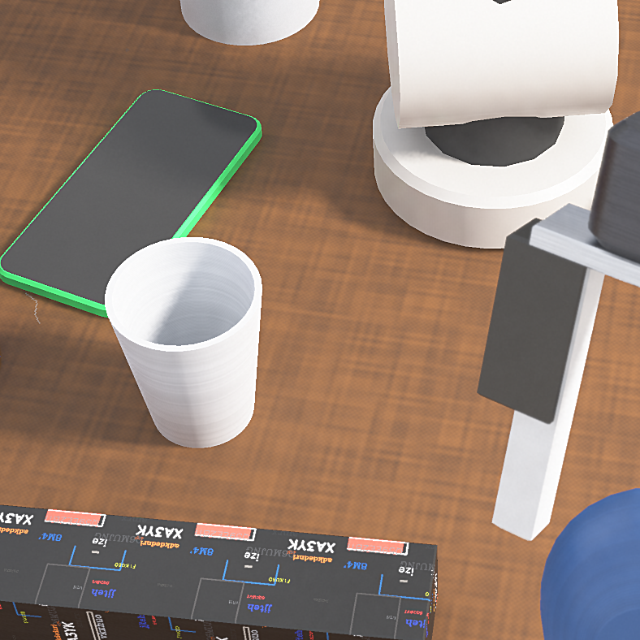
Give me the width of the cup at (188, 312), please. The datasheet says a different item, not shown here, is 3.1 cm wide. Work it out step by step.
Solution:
Depth ~ 68.3 cm
Edge pixels: (131, 368), (260, 312)
Size in the image = sqrt((260 - 131)**2 + (368 - 312)**2) = 141 px
Focal length ~ 1640 px
True size = depth * size in the image / focal length = 68.3 * 141 / 1640 = 5.9 cm
